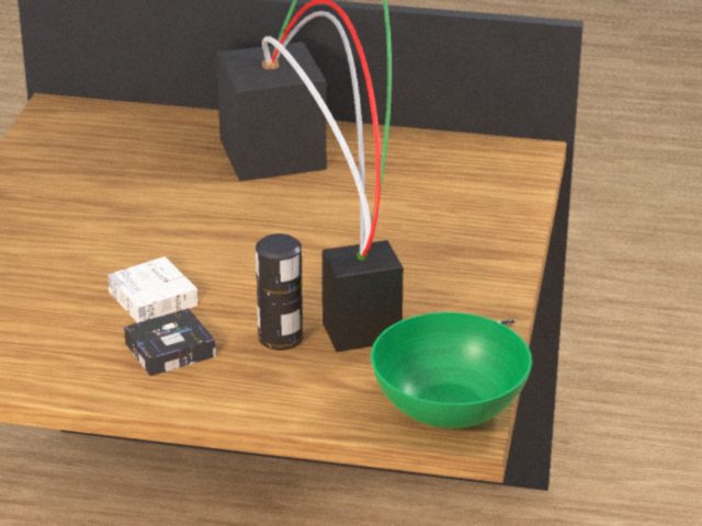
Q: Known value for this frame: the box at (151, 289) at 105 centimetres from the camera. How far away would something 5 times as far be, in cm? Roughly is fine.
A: 525
